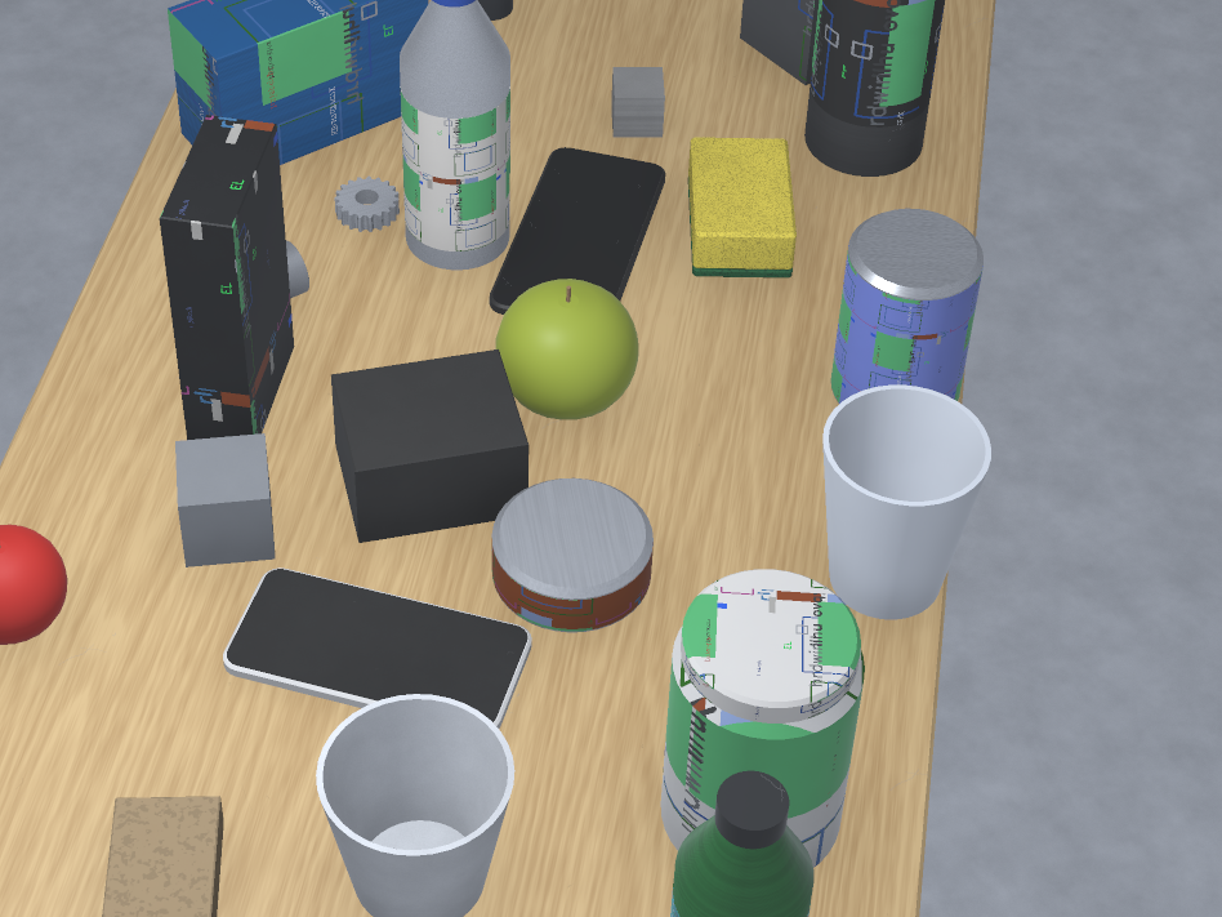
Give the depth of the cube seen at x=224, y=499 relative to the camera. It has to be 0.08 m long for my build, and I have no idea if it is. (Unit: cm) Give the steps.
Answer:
Physical span ≈ 6.7 cm
Edges: (218, 437), (229, 563)
Span in the image = √((229 − 218)² + (563 − 437)²) = 126 px
Focal length ≈ 2480 px
Distance = focal length × physical span ÷ span in the image = 2480 × 6.7 ÷ 126 = 131.9 cm
